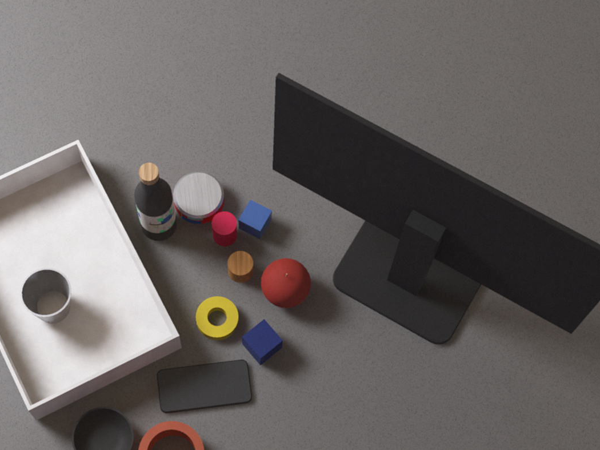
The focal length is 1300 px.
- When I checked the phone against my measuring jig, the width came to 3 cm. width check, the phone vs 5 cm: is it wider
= nope
